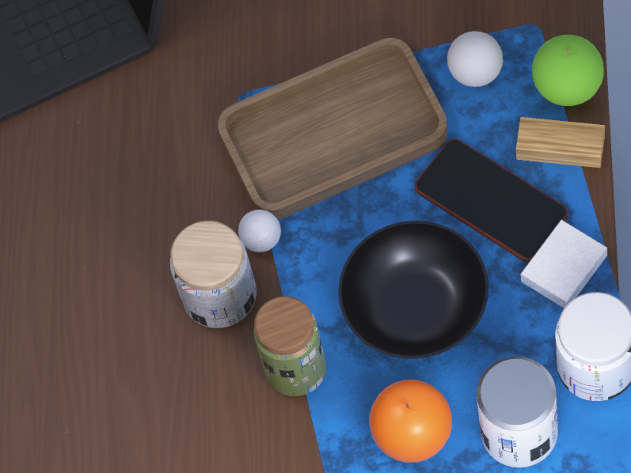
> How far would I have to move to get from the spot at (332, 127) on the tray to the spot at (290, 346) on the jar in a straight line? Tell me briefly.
About 0.31 m, straight-line.
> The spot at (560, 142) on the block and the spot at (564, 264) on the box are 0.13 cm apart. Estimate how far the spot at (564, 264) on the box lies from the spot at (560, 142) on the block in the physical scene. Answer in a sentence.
Roughly 0.13 m. The 0.13 cm figure must have the wrong number or unit.
